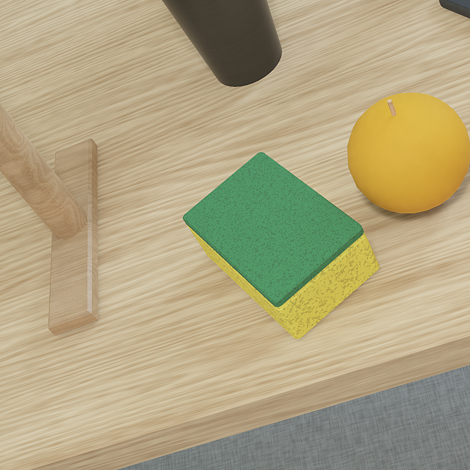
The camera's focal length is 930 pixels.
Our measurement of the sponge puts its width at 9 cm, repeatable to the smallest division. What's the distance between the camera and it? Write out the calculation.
Physical span = 9.0 cm (as stated)
Endpoints: (239, 286), (323, 197)
Apparent span = sqrt((323 - 239)^2 + (286 - 197)^2) = 122 px
Depth = focal length * physical span / apparent span = 930 * 9.0 / 122 = 68.6 cm
